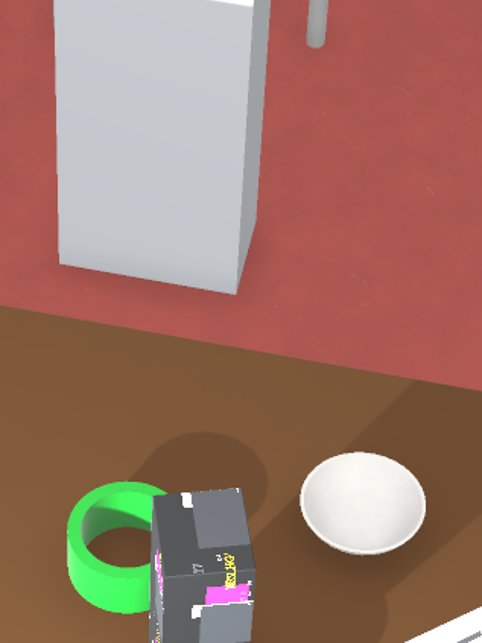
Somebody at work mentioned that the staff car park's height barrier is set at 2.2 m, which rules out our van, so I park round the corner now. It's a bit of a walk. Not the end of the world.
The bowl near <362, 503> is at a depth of 2.12 m.
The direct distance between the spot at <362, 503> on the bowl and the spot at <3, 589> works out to 0.31 m.
